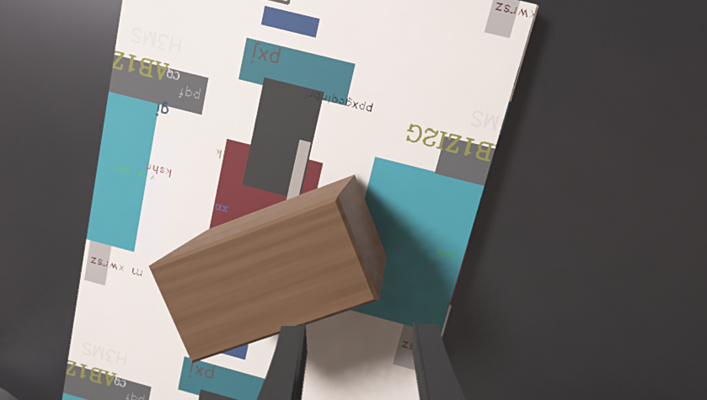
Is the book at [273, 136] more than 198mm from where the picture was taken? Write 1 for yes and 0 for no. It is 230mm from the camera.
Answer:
1
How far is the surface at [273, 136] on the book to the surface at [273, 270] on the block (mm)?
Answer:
71mm
